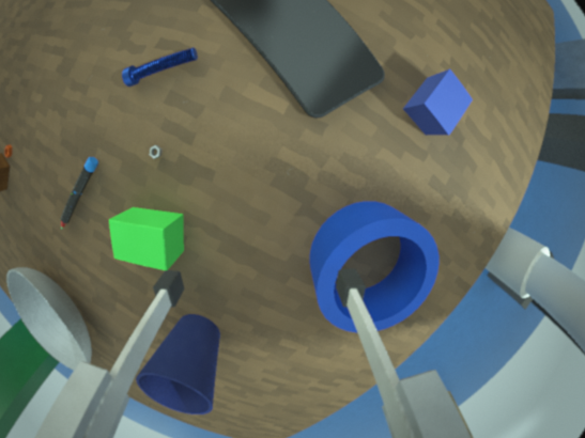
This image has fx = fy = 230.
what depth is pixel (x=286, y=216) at Its depth is about 188mm.
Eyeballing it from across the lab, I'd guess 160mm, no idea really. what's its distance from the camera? I'd estimate 188mm.
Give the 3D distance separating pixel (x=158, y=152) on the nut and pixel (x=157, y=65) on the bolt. About 73mm.
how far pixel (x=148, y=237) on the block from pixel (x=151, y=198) Straight line: 47mm.
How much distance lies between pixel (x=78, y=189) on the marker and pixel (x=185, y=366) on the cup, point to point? Around 197mm.
